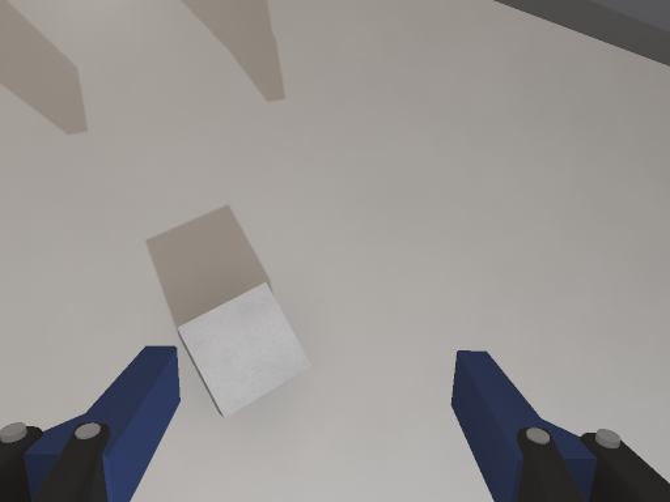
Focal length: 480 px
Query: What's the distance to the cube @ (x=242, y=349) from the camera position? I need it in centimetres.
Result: Around 21.9 cm.
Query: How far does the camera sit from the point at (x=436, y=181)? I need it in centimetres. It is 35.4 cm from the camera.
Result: 35.4 cm.
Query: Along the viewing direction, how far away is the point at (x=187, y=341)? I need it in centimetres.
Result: Around 23.1 cm.
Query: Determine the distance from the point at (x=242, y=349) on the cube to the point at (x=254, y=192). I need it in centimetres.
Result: Around 11.4 cm.
